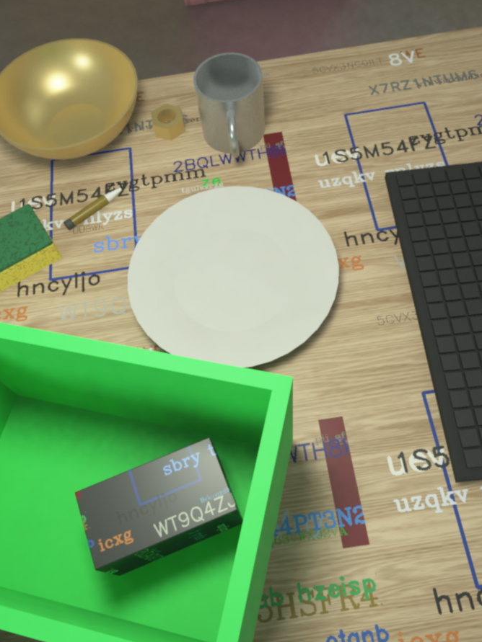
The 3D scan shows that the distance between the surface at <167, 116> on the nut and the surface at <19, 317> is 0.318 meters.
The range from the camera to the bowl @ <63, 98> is 0.801 meters.
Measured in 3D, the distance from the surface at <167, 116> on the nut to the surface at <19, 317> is 0.318 meters.
